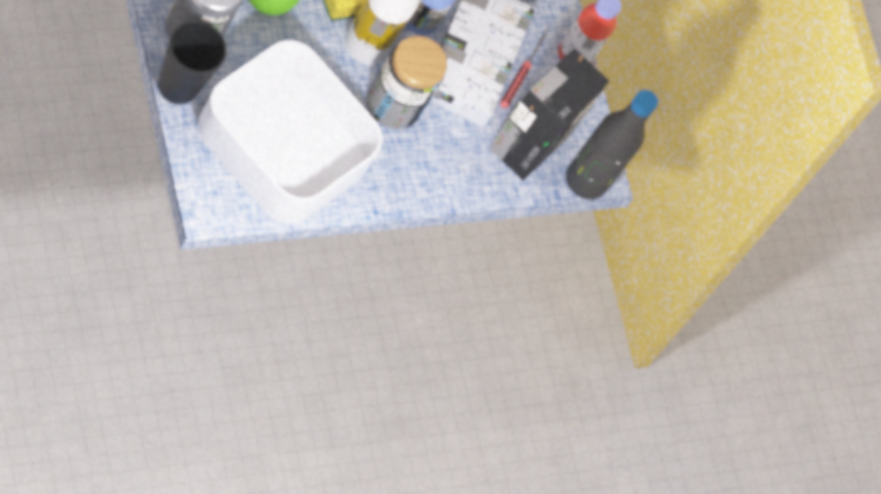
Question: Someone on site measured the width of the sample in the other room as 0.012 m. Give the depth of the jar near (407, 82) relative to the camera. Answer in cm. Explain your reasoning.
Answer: Physical size ~ 7.2 cm
Edge pixels: (384, 67), (431, 98)
Apparent size = sqrt((431 - 384)**2 + (98 - 67)**2) = 56 px
Focal length ~ 3910 px
Distance from the camera = focal length * physical size / apparent size = 3910 * 7.2 / 56 = 502.7 cm
